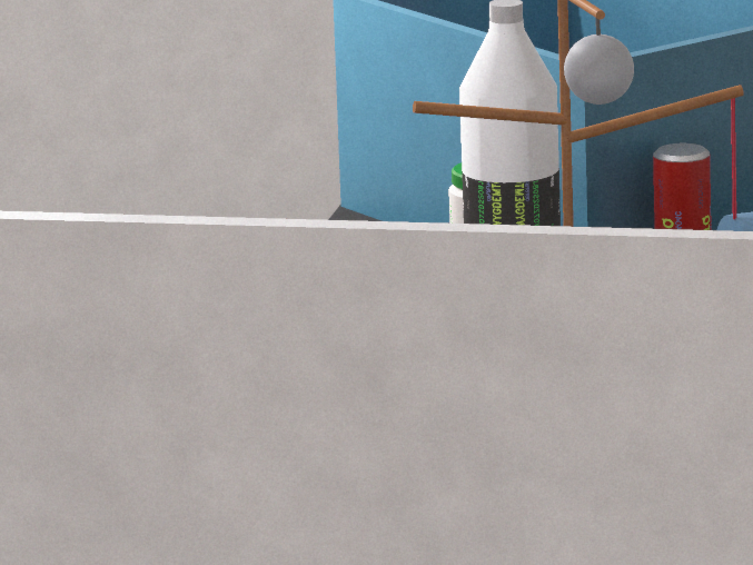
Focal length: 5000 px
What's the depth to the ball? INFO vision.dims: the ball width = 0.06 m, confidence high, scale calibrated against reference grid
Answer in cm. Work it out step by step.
Real span: about 6.0 cm (as stated)
Edges: (564, 69), (633, 69)
Apparent span = 633 - 564 = 69 px
Distance from the camera = focal length * real span / apparent span = 5000 * 6.0 / 69 = 434.8 cm
